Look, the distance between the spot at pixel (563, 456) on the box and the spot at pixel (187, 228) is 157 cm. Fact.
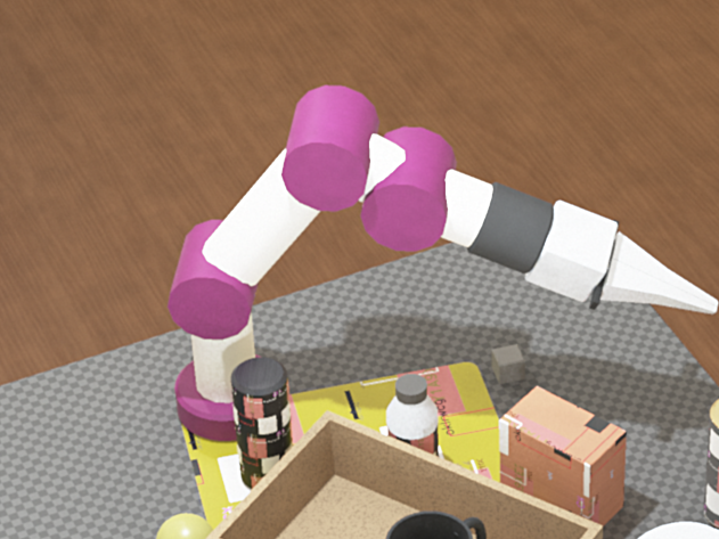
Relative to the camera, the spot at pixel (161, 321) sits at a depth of 373 cm.
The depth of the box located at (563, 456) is 240 cm.
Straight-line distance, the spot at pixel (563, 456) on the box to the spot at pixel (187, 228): 157 cm.
